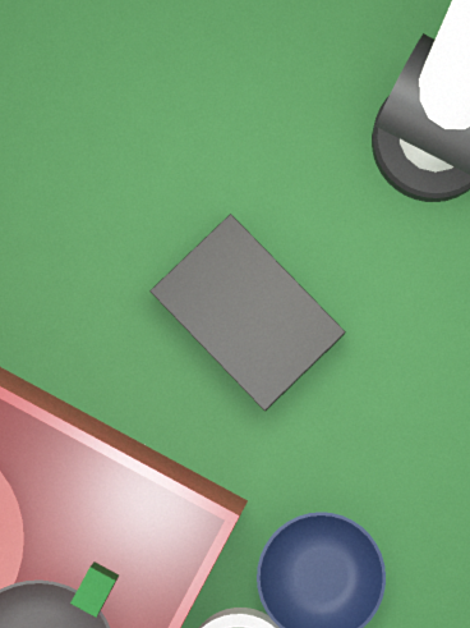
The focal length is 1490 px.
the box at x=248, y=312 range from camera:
1.35 metres.
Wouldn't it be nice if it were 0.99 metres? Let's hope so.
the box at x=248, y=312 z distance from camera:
1.35 metres.
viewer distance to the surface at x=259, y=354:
1.35 metres.
